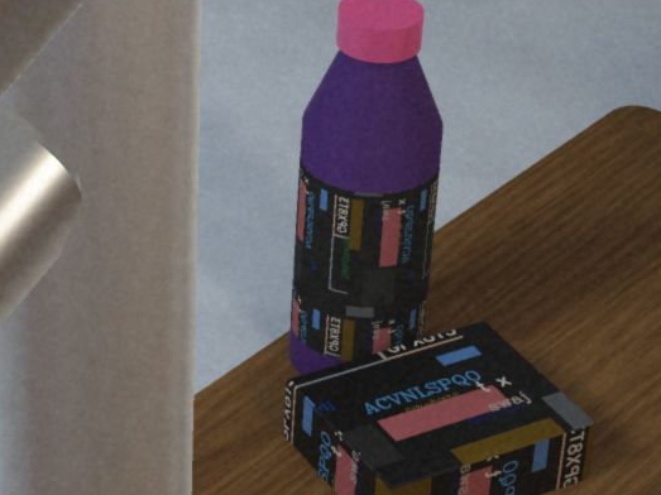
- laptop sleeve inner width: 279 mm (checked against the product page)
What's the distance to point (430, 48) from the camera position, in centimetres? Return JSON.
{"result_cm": 111.5}
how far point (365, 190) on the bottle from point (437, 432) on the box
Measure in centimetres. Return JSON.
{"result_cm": 8.9}
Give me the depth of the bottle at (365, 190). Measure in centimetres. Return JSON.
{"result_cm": 82.9}
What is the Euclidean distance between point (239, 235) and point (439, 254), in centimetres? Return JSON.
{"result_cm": 8.2}
